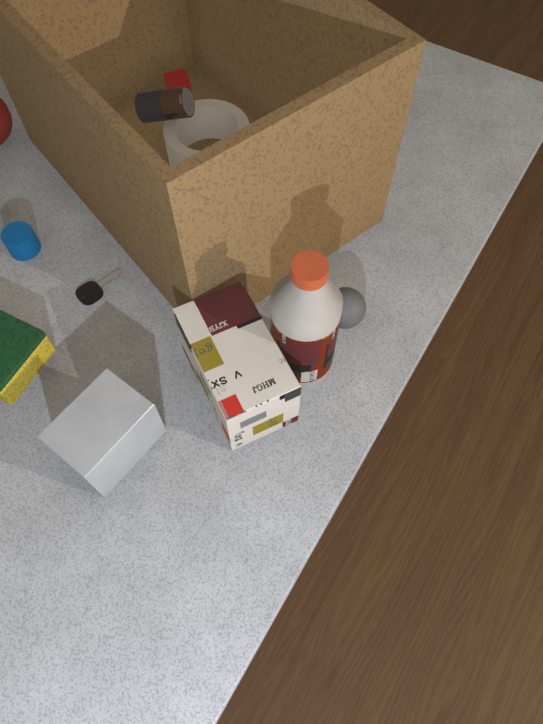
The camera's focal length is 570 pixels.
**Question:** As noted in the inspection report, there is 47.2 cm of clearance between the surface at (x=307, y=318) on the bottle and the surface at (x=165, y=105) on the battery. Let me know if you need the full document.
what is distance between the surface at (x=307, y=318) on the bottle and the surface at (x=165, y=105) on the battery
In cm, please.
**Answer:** 47.2 cm

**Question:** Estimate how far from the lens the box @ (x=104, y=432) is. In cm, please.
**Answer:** 65.5 cm

